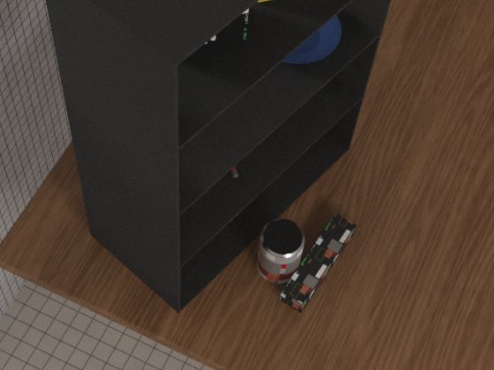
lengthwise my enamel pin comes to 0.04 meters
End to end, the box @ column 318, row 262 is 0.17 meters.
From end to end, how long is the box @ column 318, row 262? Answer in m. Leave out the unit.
0.17
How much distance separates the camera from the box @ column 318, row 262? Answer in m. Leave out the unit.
1.44
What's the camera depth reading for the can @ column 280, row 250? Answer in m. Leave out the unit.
1.38
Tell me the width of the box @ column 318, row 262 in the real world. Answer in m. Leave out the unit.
0.04
